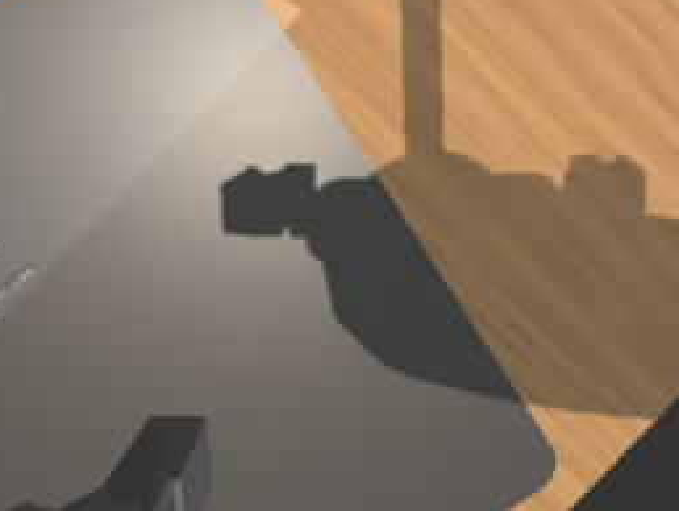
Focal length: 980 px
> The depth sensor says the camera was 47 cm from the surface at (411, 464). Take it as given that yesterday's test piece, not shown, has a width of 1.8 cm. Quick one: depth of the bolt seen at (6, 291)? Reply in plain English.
The z-distance from the camera to the bolt seen at (6, 291) is 44.4 cm.
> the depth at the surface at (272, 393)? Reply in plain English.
Along the camera's viewing axis, the surface at (272, 393) is 46 cm out.
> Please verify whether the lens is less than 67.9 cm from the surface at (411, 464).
yes
